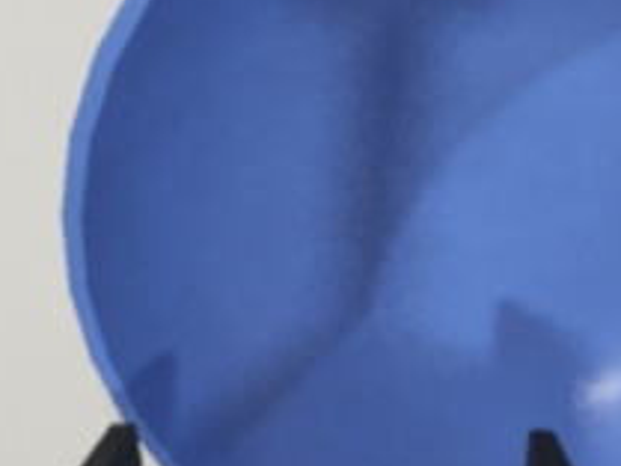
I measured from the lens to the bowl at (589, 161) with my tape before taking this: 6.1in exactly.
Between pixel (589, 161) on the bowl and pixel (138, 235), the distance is 3.3in.
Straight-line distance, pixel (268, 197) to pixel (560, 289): 2.5in.
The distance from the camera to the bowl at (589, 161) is 6.1in.
